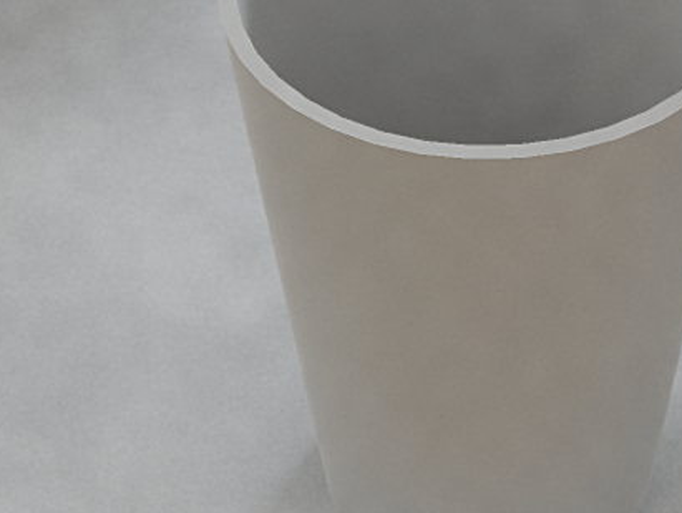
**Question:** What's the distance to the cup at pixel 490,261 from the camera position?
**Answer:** ~0.463 meters

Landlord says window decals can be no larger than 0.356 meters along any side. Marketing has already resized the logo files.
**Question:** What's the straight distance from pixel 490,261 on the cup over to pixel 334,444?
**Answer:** ~0.071 meters

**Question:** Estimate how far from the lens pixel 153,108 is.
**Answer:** ~0.626 meters

